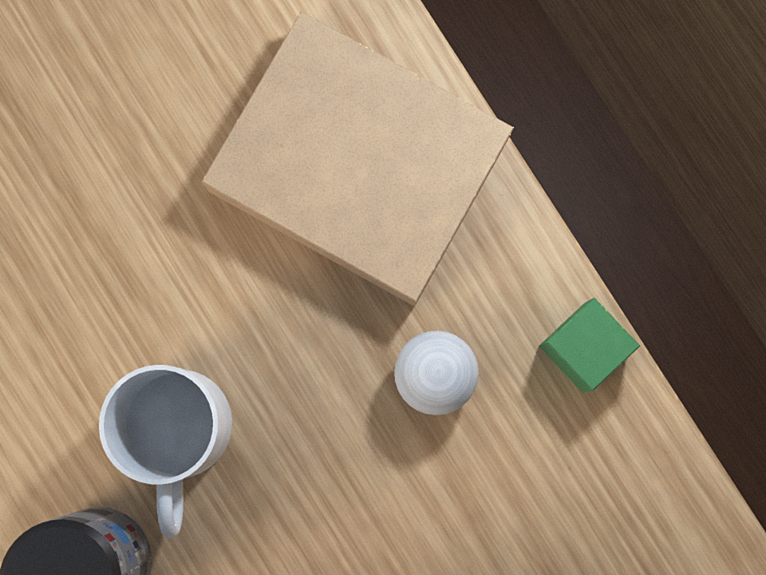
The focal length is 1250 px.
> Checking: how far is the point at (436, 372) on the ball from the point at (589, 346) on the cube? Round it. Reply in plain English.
I'd say 10 centimeters.
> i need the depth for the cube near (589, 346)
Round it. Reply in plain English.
Around 83 centimeters.
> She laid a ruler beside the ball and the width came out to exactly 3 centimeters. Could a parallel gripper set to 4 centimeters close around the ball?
Yep
